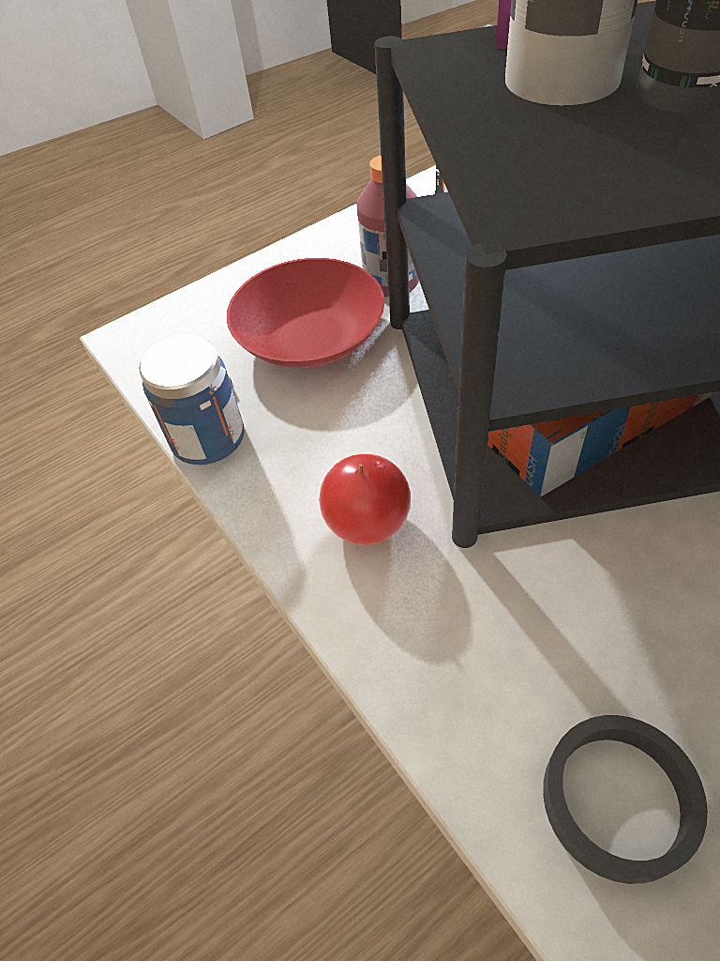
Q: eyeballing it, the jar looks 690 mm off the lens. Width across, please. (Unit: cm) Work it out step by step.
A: Depth ≈ 59.5 cm
Endpoints: (156, 416), (230, 382)
Span in the image = √((230 - 156)² + (416 - 382)²) = 81 px
Focal length ≈ 690 px
Actual span = depth · span in the image / focal length = 59.5 · 81 / 690 = 7.0 cm
